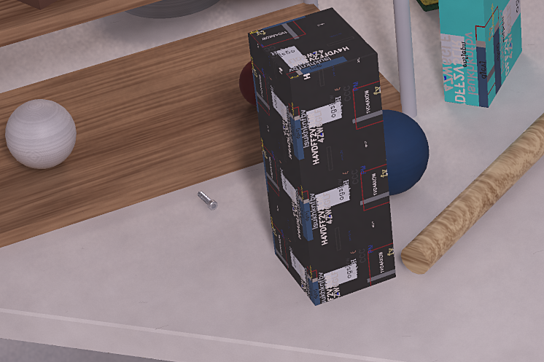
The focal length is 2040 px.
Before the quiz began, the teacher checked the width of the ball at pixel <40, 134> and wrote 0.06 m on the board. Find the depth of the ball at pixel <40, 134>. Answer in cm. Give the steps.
Physical size = 6.0 cm (given)
Edge pixels: (5, 134), (76, 134)
Size in pixels = 76 - 5 = 71 px
Depth = focal length * physical size / size in pixels = 2040 * 6.0 / 71 = 172.4 cm
